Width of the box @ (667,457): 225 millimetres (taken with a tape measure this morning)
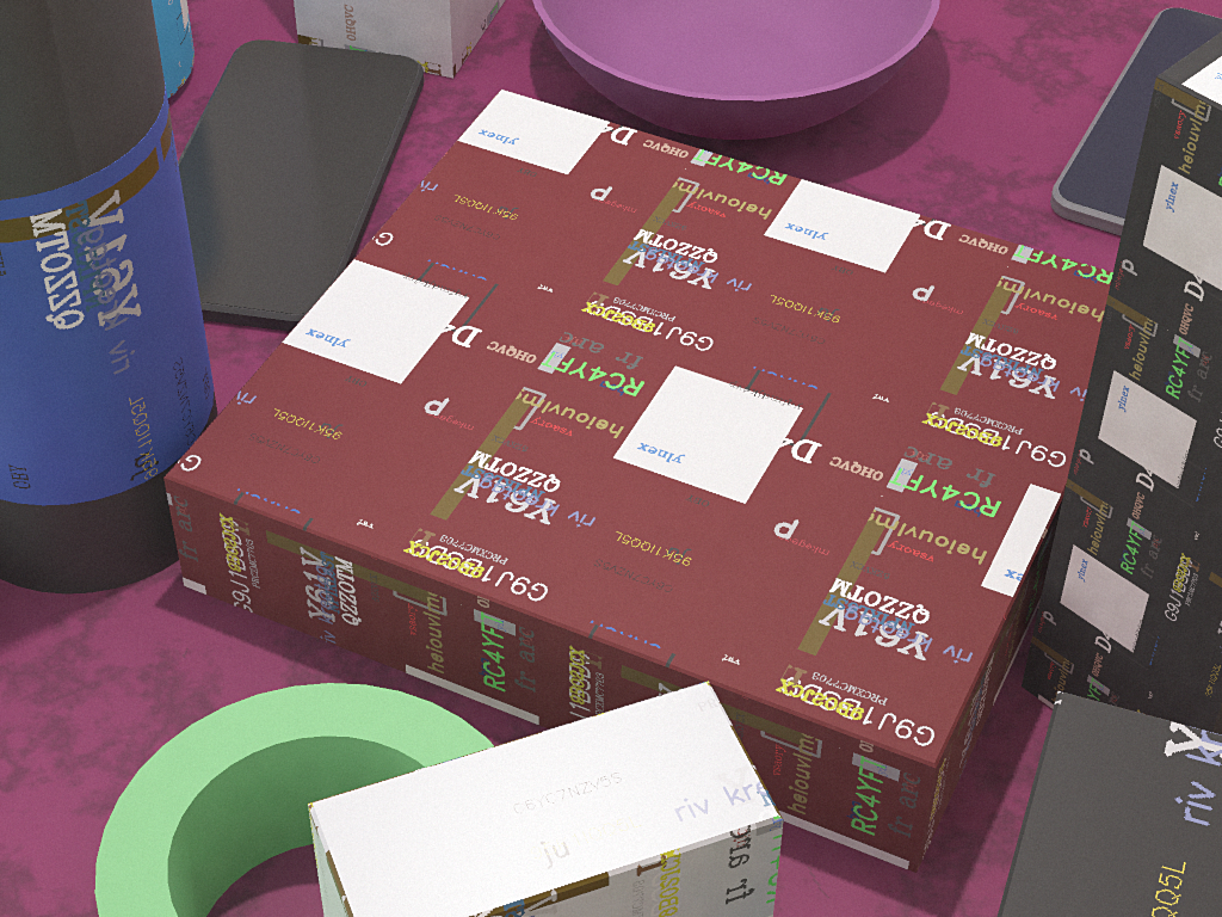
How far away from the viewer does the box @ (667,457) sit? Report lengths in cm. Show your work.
Physical span = 22.5 cm (as stated)
Opposite edges: (318, 299), (1044, 584)
Span in the image = sqrt((1044 - 318)**2 + (584 - 299)**2) = 780 px
Focal length ~ 2240 px
Depth = focal length * physical span / span in the image = 2240 * 22.5 / 780 = 64.6 cm
